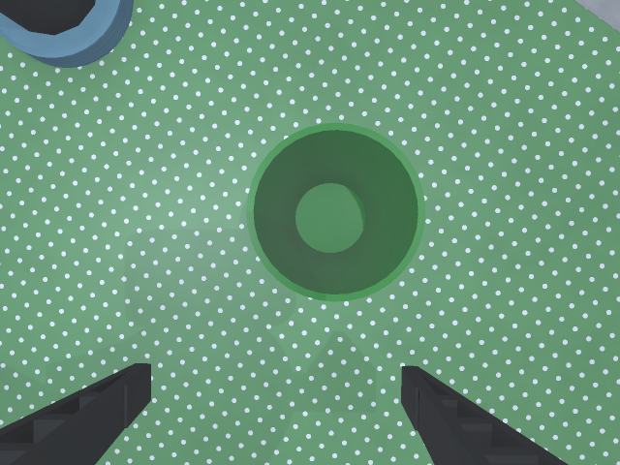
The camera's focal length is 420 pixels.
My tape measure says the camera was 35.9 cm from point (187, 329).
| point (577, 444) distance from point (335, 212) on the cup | 27.9 cm |
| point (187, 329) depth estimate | 35.9 cm |
